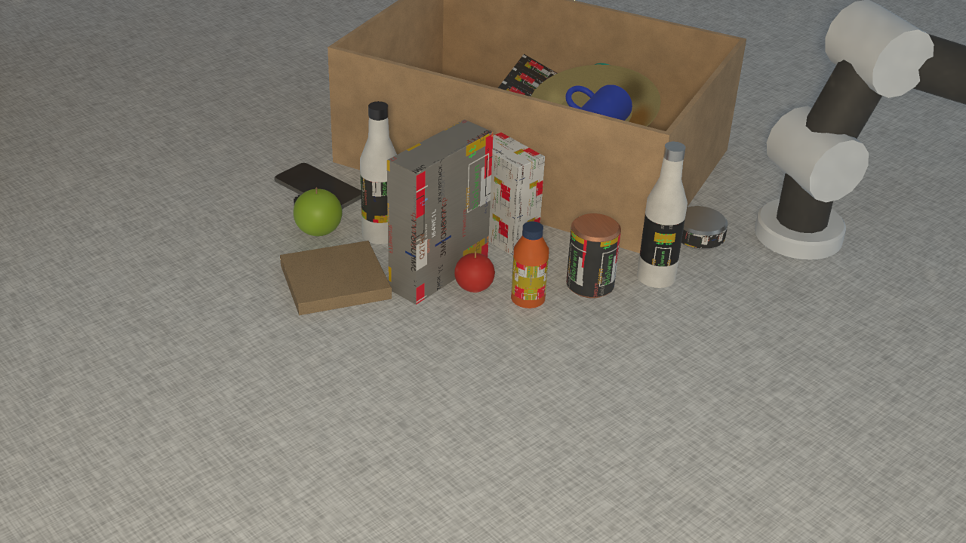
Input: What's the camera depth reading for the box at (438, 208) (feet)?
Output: 5.6 feet
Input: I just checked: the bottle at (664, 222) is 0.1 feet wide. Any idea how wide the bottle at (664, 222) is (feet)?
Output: 0.1 feet
